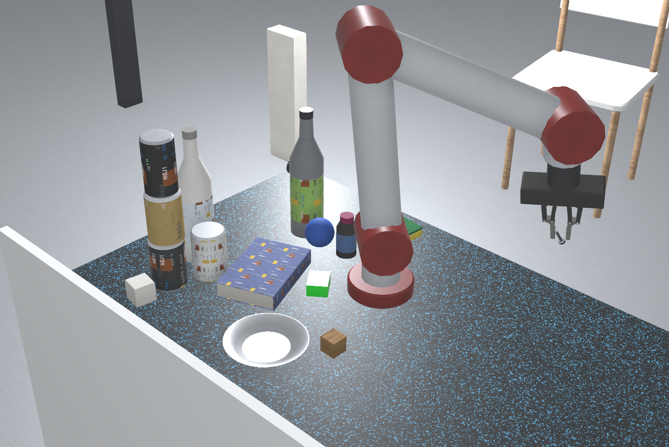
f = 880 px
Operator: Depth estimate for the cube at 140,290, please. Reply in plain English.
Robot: The scene depth at the cube at 140,290 is 176 centimetres.
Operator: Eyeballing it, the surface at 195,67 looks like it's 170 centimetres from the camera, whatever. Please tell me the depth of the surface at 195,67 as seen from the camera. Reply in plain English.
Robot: The depth of the surface at 195,67 is 460 centimetres.
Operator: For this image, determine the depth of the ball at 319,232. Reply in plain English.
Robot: Seen from the camera, the ball at 319,232 lies at a depth of 193 centimetres.
